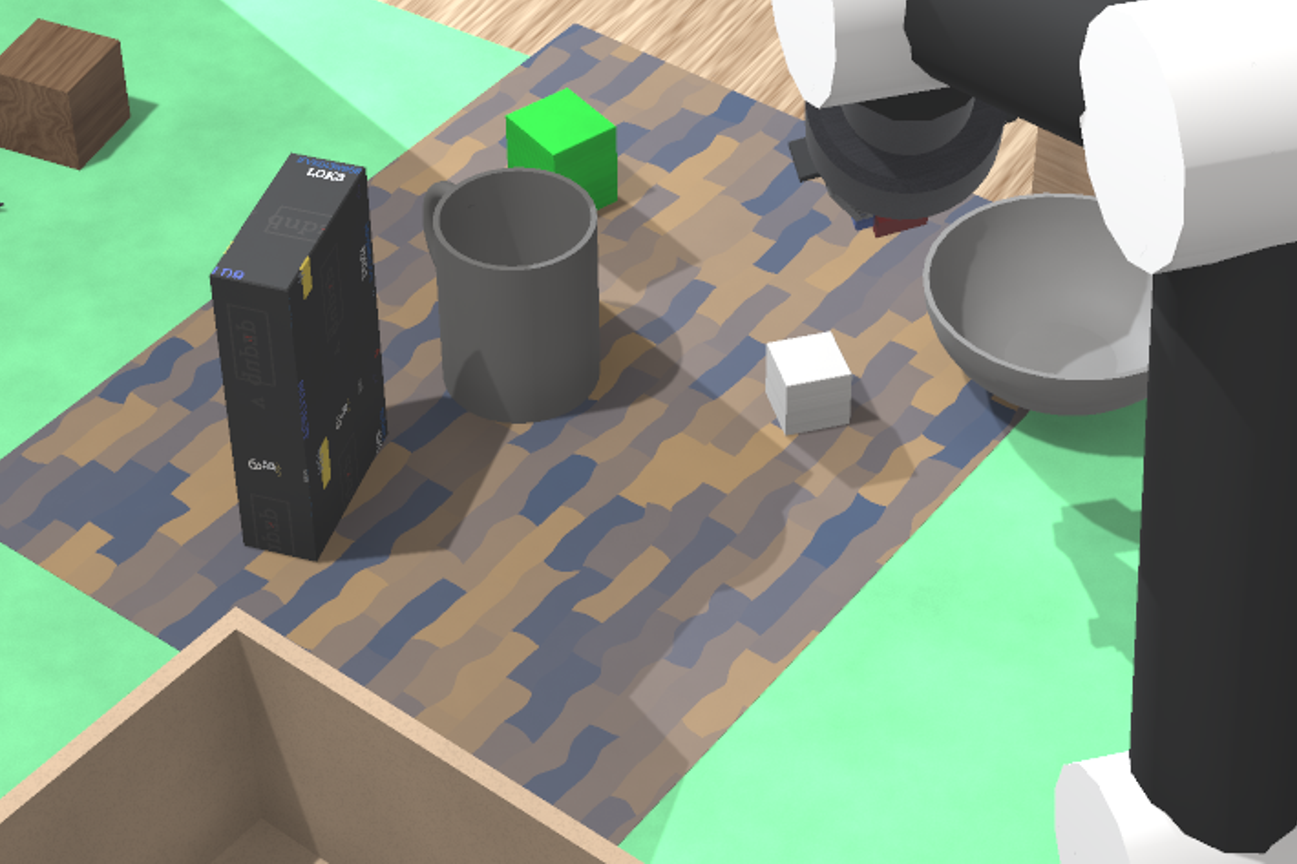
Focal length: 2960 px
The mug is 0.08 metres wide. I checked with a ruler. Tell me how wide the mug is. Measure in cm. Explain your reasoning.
Actual size = 8.0 cm (from the question)
So the width is 8.0 cm.
